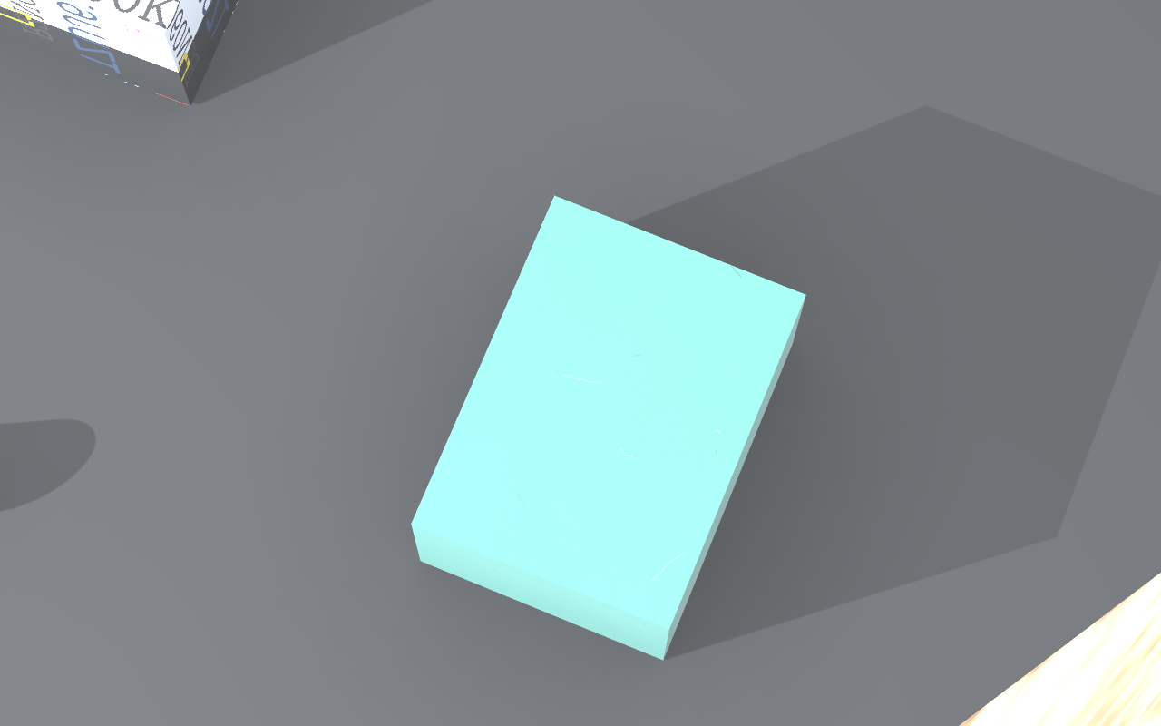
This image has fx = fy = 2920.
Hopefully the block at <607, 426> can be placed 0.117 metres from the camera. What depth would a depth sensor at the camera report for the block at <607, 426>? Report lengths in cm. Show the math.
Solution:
Physical size ≈ 7.0 cm
Edges: (531, 605), (679, 245)
Size in the image = √((679 − 531)² + (605 − 245)²) = 389 px
Depth = focal length × physical size ÷ size in the image = 2920 × 7.0 ÷ 389 = 52.5 cm
